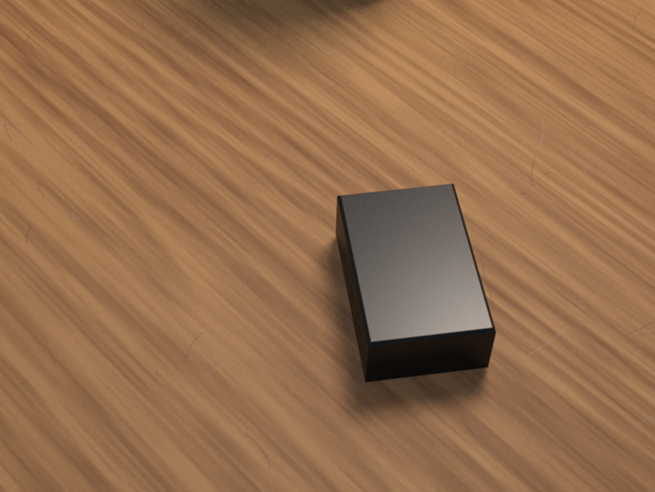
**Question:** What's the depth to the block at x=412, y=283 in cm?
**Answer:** 35.9 centimetres

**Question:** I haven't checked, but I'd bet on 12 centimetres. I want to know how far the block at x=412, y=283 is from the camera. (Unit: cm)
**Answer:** 35.9 centimetres

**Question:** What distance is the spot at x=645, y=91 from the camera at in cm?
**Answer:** 44.4 centimetres

